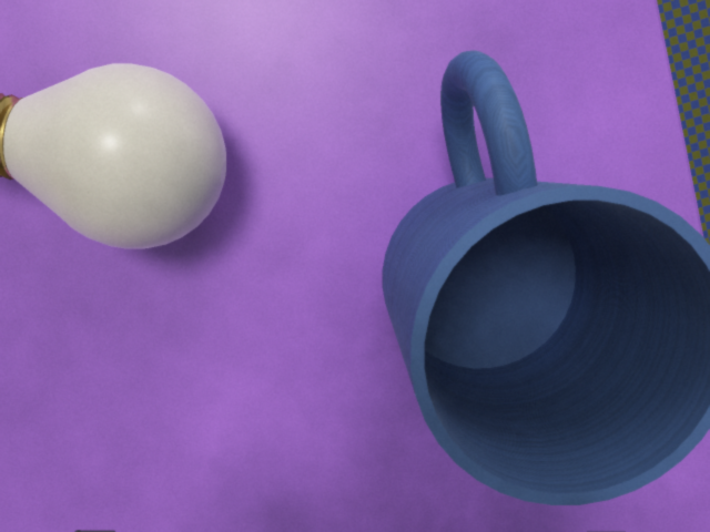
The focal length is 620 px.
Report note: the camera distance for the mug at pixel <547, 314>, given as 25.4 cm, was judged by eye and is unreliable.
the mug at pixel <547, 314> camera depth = 22.7 cm.
